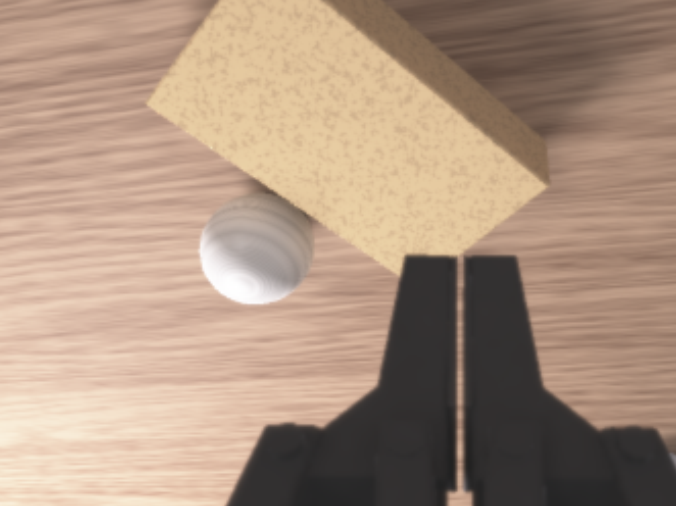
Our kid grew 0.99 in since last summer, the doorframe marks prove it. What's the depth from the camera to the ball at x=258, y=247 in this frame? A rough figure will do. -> 10 in
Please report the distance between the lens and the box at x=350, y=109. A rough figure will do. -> 8 in
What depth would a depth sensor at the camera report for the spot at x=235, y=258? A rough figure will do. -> 10 in
